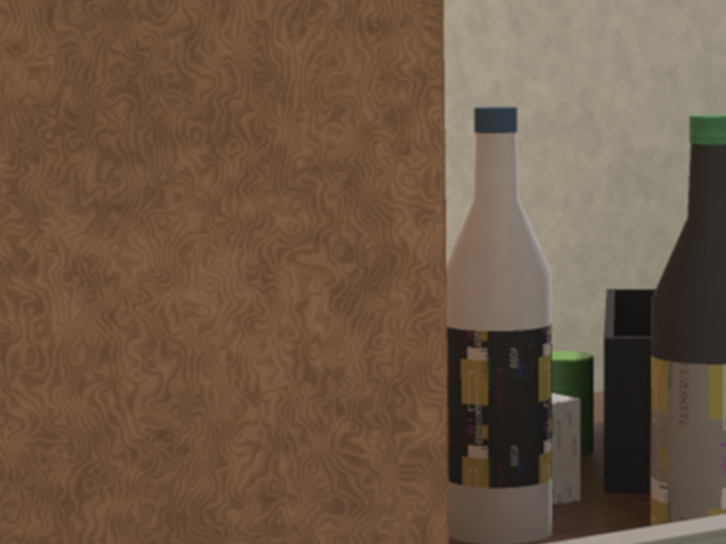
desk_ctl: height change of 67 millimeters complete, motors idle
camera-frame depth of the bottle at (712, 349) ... 1363 millimeters.
